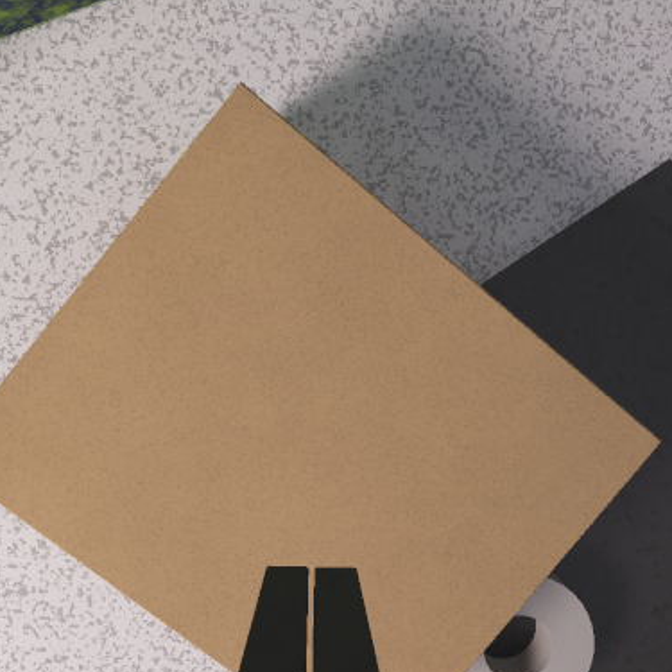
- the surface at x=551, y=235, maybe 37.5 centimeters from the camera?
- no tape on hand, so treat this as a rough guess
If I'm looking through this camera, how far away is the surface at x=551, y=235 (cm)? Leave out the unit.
30.4

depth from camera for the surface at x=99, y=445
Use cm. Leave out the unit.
22.4

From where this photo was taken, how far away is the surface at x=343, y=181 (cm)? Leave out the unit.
22.5

